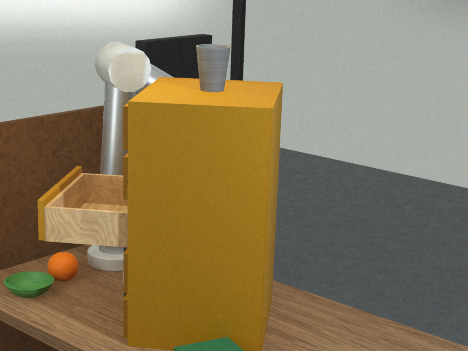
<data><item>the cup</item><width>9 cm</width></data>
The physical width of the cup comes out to 9 cm.
